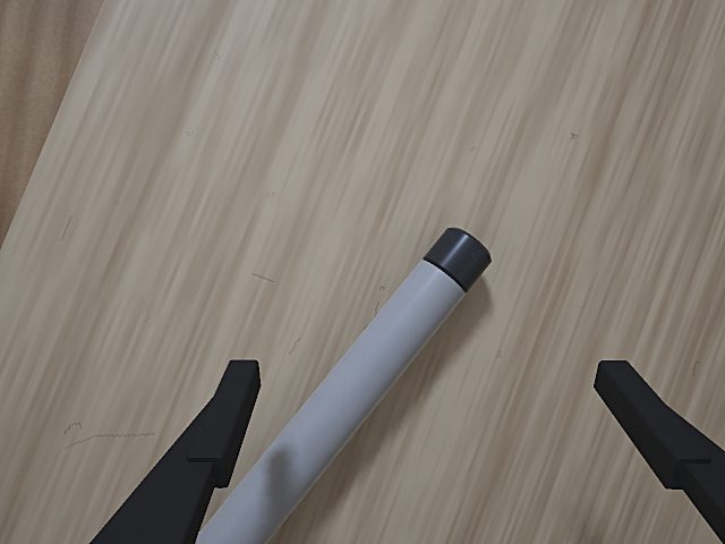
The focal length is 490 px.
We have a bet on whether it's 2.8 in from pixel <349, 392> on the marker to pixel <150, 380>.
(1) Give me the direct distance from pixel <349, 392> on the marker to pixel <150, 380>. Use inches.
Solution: 2.1 in
